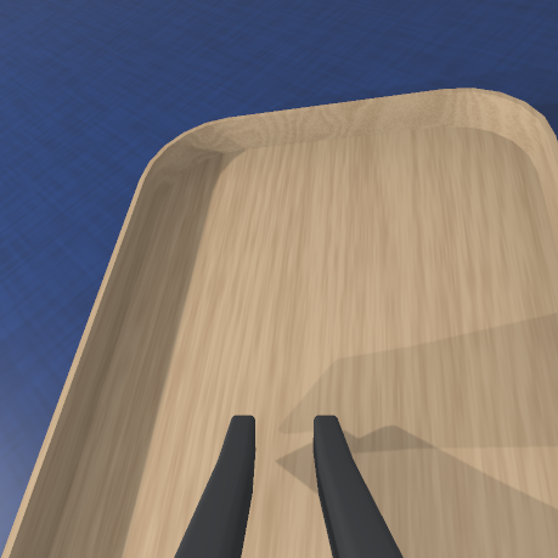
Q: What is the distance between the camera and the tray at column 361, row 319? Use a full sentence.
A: The tray at column 361, row 319 has a depth from the camera of 193 mm.
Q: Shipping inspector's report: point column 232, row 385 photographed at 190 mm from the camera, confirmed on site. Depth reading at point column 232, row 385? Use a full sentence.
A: Seen from the camera, point column 232, row 385 lies at a depth of 190 mm.
